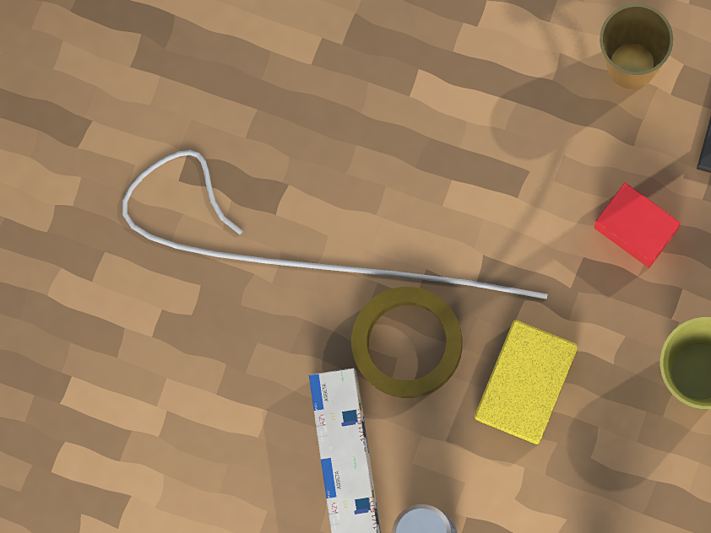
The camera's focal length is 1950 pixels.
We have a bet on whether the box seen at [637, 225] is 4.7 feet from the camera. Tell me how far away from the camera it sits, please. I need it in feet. 6.1 feet or so.
